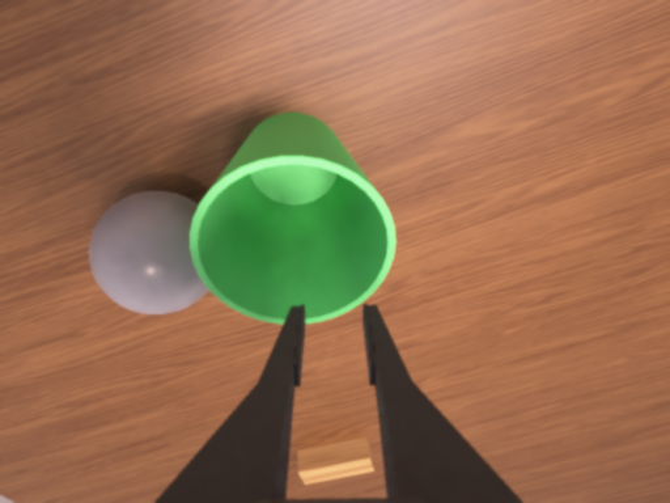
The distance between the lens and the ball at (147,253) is 7.7 inches.
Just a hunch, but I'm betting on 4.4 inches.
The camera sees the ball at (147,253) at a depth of 7.7 inches.
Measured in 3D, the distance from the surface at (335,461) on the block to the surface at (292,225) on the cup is 10.8 inches.
